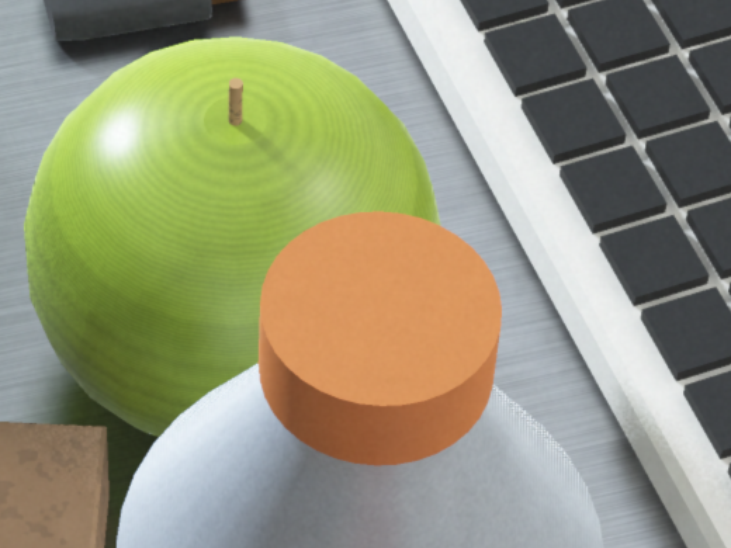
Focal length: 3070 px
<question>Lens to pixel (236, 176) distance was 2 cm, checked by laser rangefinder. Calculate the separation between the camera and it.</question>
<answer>About 54.1 cm, going by the photo. Is 2 cm a typo?</answer>
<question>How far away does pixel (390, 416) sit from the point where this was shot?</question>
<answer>37.3 cm</answer>
